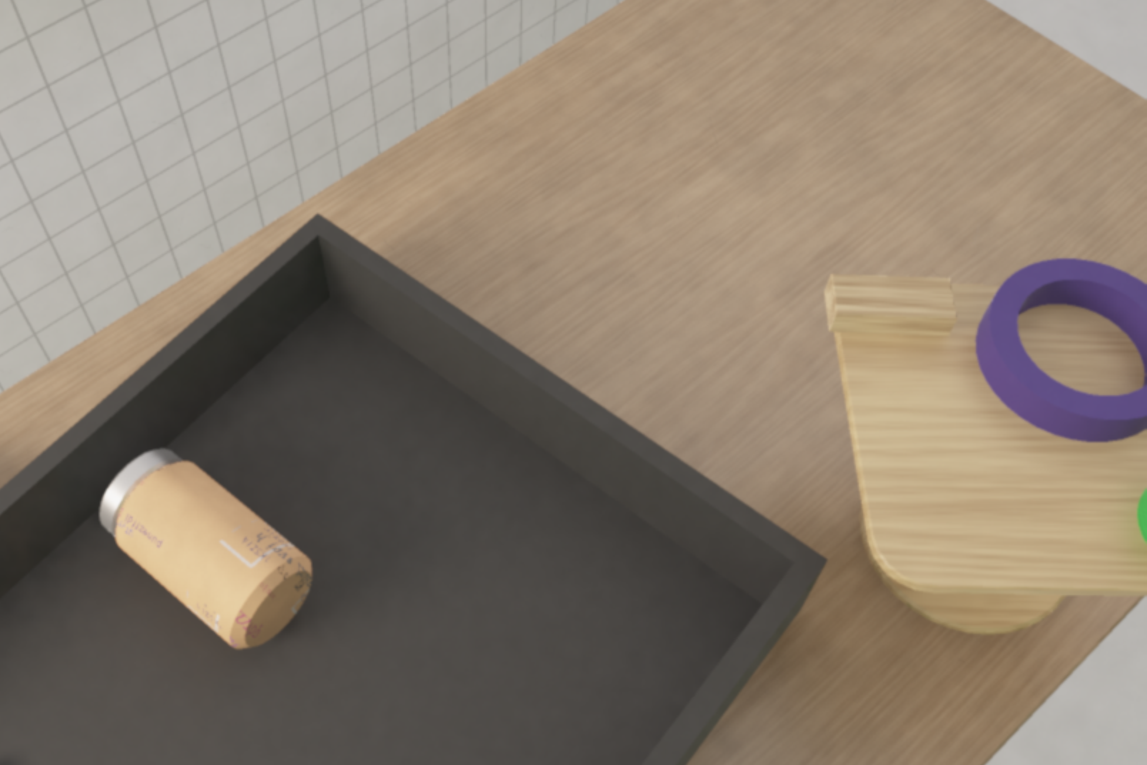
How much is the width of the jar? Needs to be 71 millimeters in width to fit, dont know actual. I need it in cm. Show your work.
Depth ≈ 74.0 cm
Opposite edges: (167, 588), (242, 504)
Size in pixels = sqrt((242 - 167)^2 + (588 - 504)^2) = 113 px
Focal length ≈ 1250 px
Actual size = depth * size in pixels / focal length = 74.0 * 113 / 1250 = 6.7 cm
